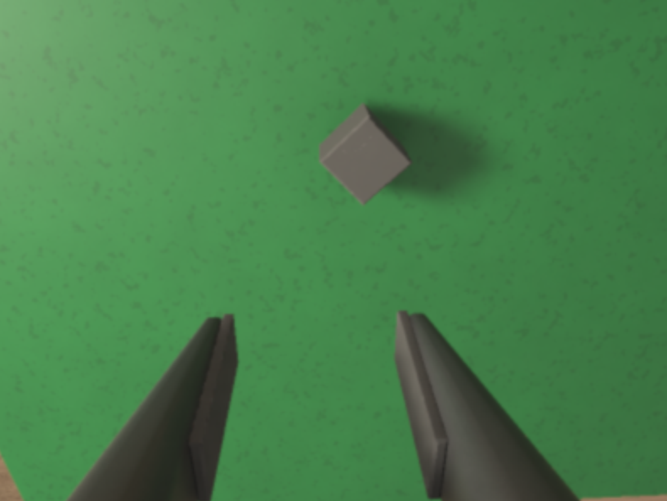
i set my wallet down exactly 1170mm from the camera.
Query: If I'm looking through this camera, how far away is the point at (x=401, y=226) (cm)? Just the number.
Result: 26.7
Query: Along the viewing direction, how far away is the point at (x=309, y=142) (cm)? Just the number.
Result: 24.4
